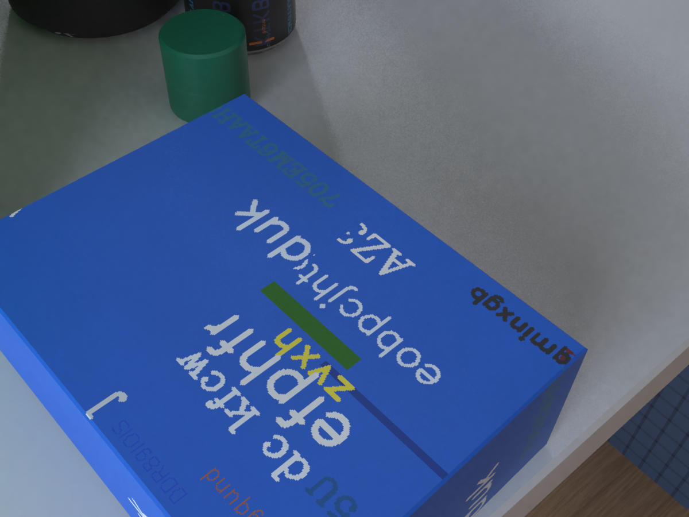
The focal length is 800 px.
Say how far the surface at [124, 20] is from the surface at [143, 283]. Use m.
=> 0.206 m
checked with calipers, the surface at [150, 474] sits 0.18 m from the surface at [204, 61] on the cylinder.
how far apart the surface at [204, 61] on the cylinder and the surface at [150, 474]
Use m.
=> 0.18 m
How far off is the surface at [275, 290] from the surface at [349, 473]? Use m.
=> 0.055 m
